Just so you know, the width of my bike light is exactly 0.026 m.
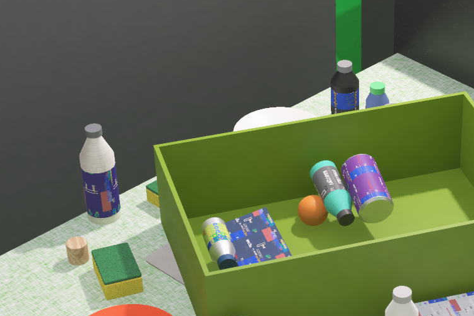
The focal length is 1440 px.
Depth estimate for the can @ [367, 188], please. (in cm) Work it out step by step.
True span ≈ 6.5 cm
Opposite edges: (350, 195), (384, 181)
Span in pixels = √((384 − 350)² + (195 − 181)²) = 37 px
Depth = focal length × true span / span in pixels = 1440 × 6.5 / 37 = 253.0 cm
